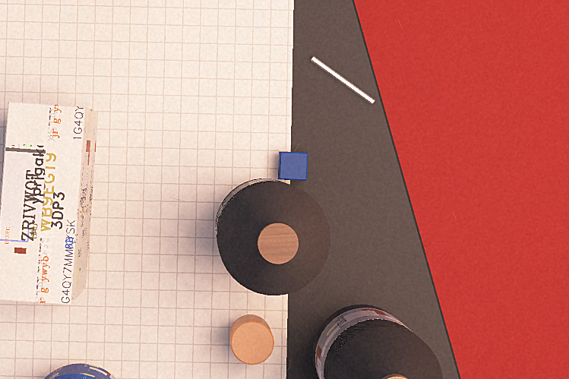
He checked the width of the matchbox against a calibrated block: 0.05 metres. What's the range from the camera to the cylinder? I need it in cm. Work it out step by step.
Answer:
Real span ≈ 3.8 cm
Edges: (229, 339), (273, 339)
Span in pixels = 273 - 229 = 44 px
Focal length ≈ 1960 px
Depth = focal length · real span / span in pixels = 1960 · 3.8 / 44 = 169.3 cm
